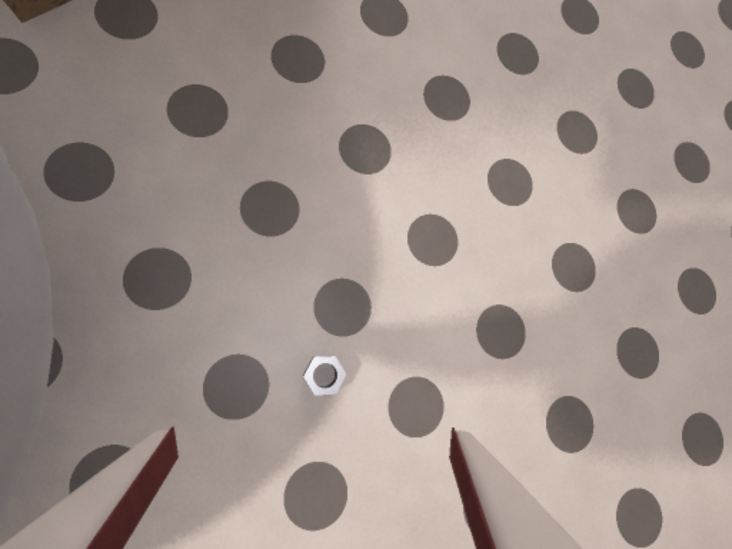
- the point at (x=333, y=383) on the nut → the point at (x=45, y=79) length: 14.9 centimeters.
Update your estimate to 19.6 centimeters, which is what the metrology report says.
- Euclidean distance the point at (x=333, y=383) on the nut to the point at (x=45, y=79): 19.6 centimeters.
